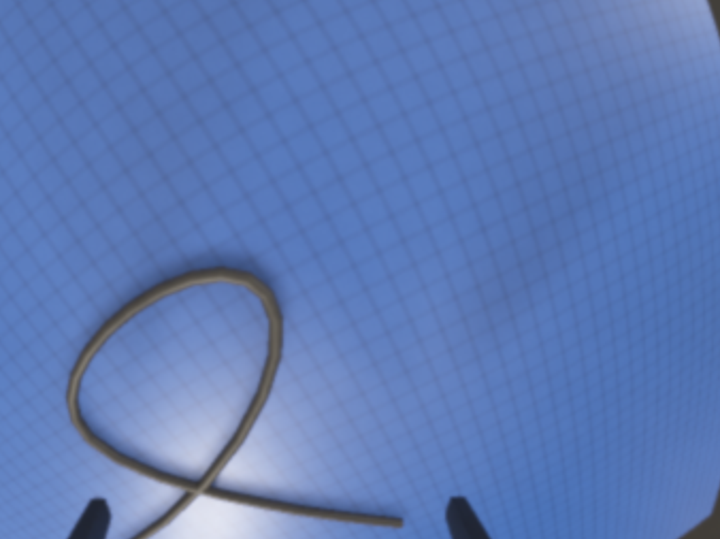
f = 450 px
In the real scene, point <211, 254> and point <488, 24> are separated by 11.4 centimetres, point to point.
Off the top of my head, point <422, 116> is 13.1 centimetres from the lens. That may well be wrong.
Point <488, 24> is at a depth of 12.5 centimetres.
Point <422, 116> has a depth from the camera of 13 centimetres.
